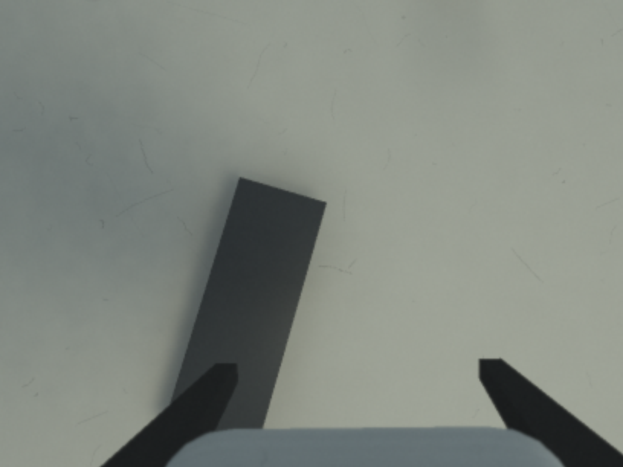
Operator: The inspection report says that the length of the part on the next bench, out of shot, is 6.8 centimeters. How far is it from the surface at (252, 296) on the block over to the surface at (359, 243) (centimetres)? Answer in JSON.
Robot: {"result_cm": 7.8}
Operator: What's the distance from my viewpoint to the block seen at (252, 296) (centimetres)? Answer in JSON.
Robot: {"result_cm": 25.5}
